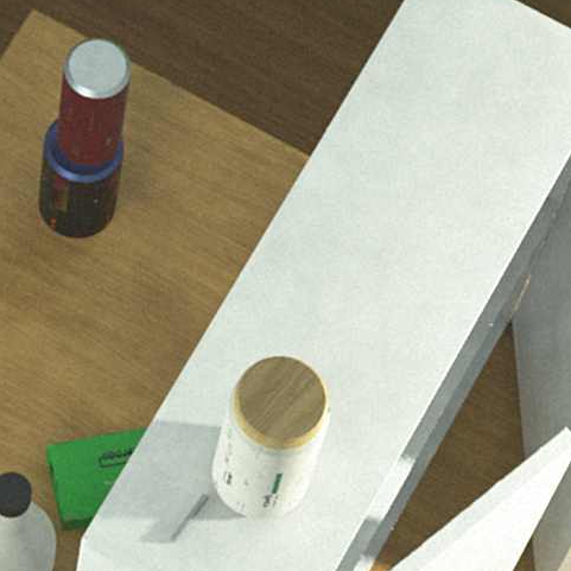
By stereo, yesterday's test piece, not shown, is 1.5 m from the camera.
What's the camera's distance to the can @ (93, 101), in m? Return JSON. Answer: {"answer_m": 2.73}
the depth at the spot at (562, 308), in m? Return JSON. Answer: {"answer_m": 2.75}
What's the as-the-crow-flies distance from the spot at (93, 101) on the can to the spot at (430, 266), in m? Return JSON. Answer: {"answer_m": 0.41}
